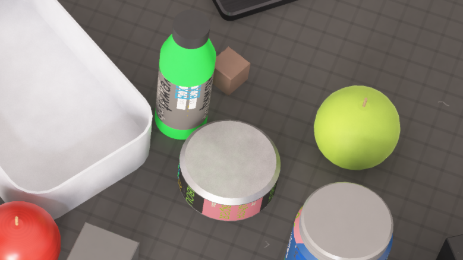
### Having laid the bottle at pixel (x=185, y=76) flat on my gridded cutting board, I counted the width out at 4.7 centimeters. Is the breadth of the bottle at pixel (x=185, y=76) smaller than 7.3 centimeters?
Yes

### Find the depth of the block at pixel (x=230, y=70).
Approximately 129.6 centimeters

